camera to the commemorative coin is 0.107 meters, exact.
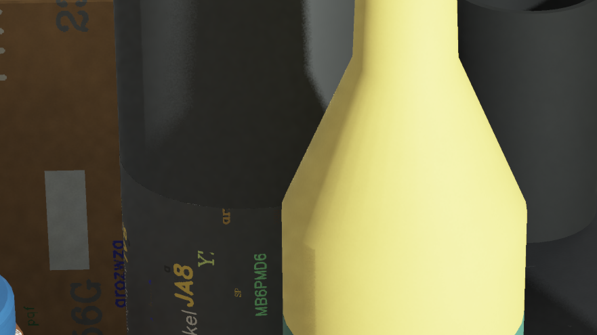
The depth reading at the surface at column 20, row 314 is 1.143 meters.
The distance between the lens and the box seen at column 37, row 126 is 1.105 meters.
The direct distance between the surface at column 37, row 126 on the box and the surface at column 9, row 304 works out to 0.173 meters.
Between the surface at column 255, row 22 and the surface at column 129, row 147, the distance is 0.075 meters.
